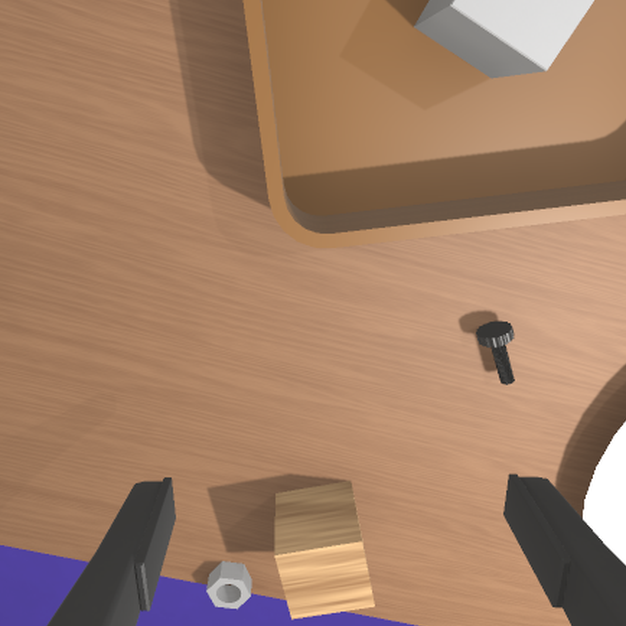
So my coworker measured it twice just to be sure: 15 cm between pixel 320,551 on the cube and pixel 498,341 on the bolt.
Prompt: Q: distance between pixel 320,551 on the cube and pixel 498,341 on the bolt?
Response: 15 cm.

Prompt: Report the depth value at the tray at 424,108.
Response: Approximately 25.4 cm.

